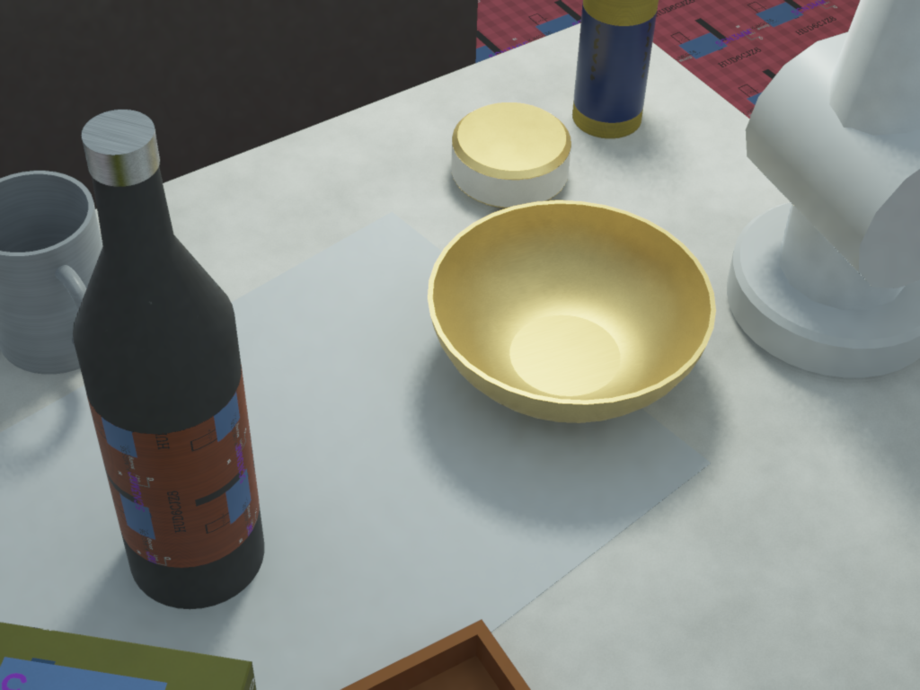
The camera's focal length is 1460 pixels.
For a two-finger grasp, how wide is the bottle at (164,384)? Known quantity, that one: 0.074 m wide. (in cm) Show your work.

True size ≈ 7.4 cm (as stated)
So the width is 7.4 cm.
